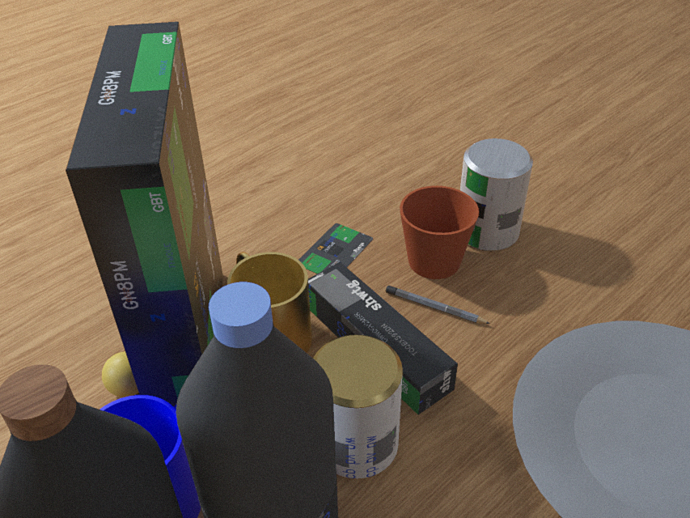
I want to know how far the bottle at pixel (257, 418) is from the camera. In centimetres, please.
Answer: roughly 37.5 cm
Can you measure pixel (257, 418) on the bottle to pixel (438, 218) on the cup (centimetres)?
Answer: roughly 50.3 cm
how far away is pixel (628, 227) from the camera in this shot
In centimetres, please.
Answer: roughly 87.9 cm
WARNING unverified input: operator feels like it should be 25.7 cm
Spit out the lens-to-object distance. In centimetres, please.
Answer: roughly 87.9 cm
